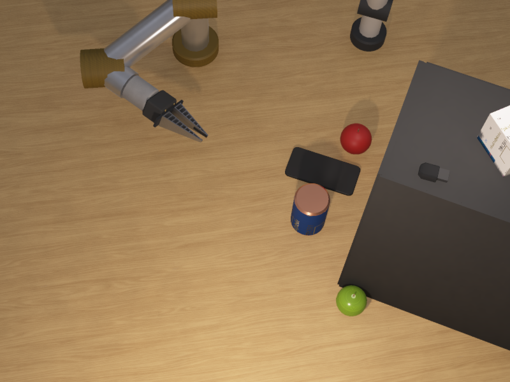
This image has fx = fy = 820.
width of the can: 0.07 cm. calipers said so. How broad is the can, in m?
About 0.07 m, going by the photo. Is 0.07 cm a typo?
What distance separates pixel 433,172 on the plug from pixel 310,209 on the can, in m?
0.45 m
